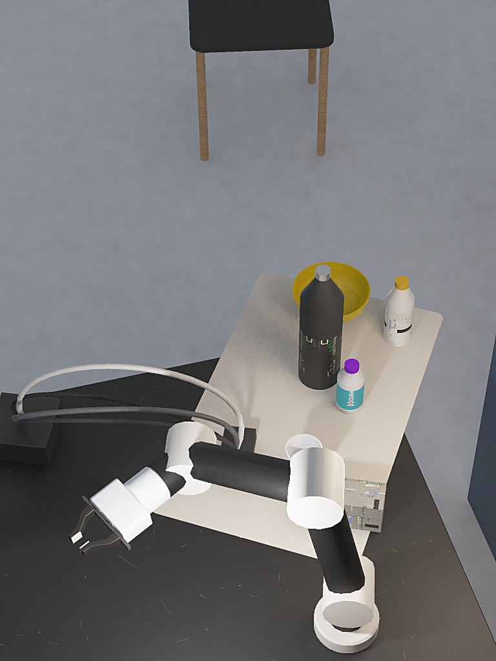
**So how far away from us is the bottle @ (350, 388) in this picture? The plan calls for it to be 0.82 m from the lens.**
2.88 m

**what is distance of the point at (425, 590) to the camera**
2.66 m

